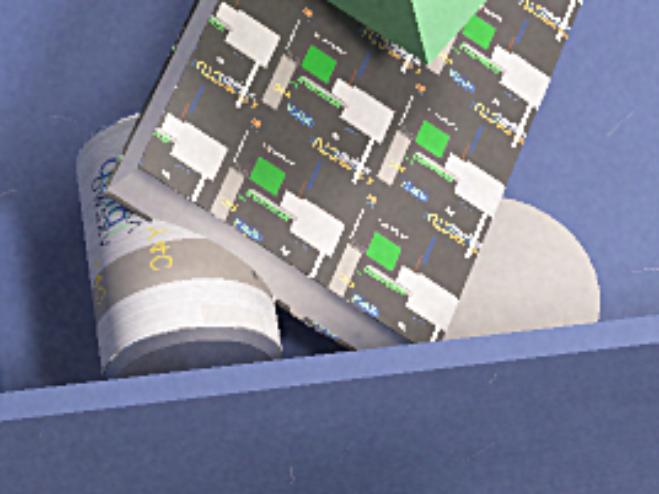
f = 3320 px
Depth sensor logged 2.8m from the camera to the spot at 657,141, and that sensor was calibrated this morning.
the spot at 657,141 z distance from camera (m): 2.8
